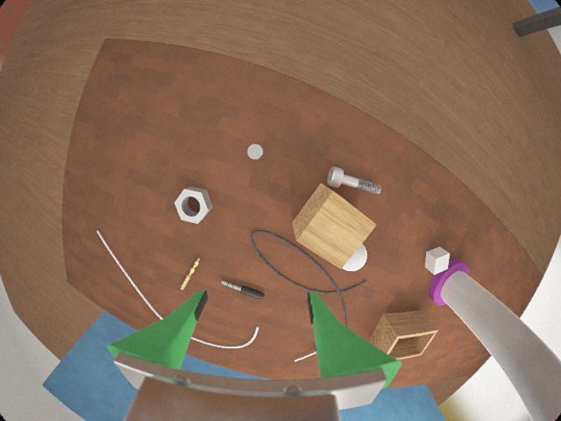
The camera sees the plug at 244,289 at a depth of 28 centimeters.
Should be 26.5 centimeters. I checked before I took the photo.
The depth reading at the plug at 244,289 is 26.5 centimeters.
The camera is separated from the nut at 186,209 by 23.7 centimeters.
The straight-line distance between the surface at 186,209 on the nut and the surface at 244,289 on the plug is 12.6 centimeters.
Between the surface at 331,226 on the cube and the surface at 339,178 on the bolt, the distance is 5.6 centimeters.
